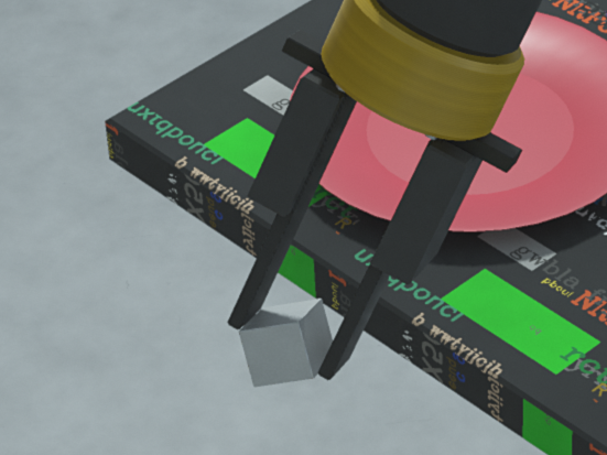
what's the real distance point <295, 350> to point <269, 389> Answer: 143.9 centimetres.
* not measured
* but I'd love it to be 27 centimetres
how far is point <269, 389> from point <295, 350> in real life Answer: 143.9 centimetres.
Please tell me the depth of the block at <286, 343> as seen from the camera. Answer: 96.1 centimetres.
